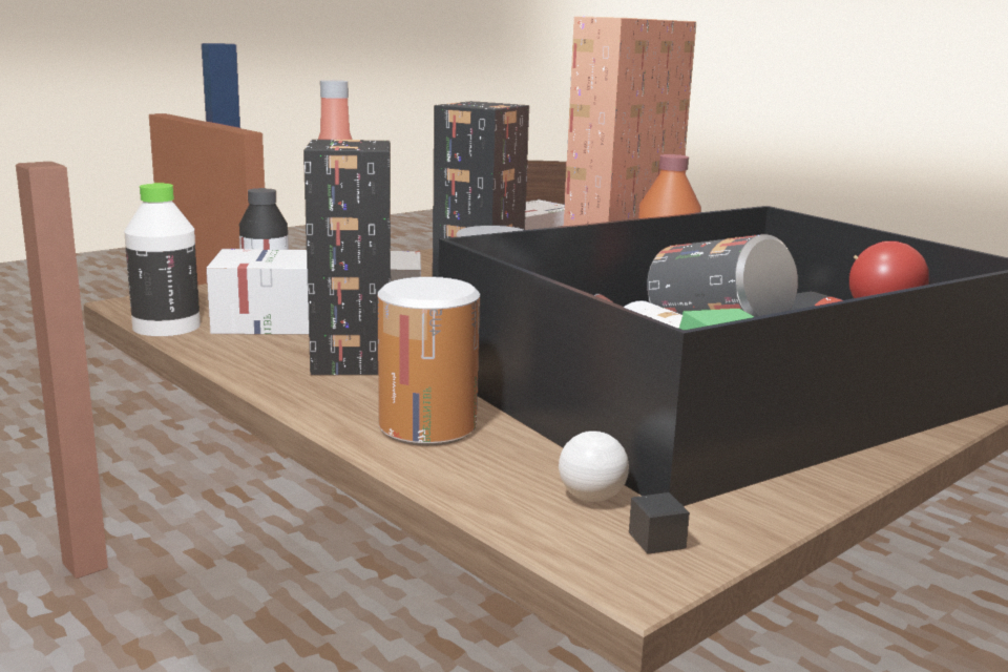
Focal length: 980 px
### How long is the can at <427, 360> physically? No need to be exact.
roughly 5 inches

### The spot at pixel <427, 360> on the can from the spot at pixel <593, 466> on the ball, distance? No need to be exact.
roughly 6 inches

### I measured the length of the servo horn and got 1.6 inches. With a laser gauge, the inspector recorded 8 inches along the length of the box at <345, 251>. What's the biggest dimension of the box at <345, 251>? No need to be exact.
8 inches

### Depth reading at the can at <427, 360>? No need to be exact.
roughly 28 inches

